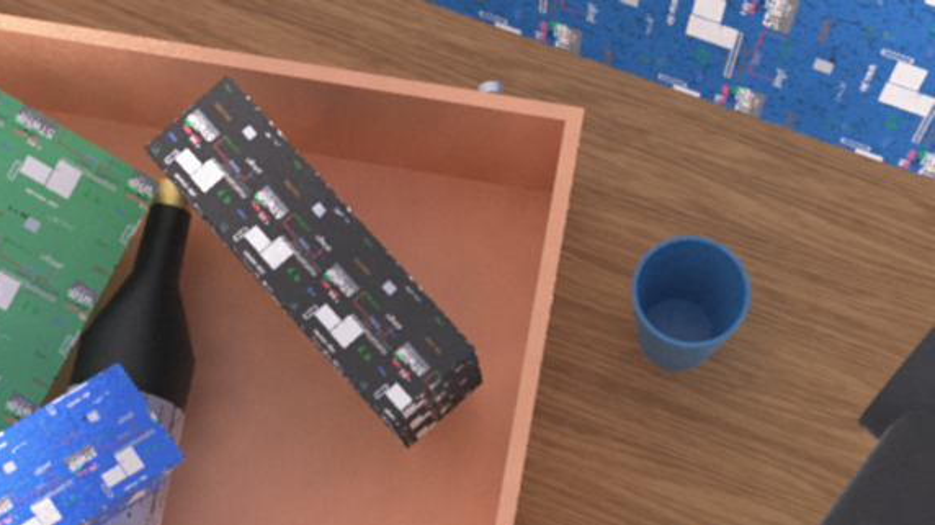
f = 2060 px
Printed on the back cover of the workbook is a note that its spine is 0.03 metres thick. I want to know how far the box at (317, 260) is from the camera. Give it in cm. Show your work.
Real span ≈ 24.8 cm
Opposite edges: (186, 112), (451, 410)
Apparent span = √((451 − 186)² + (410 − 112)²) = 399 px
Distance from the camera = focal length × real span ÷ apparent span = 2060 × 24.8 ÷ 399 = 128.0 cm
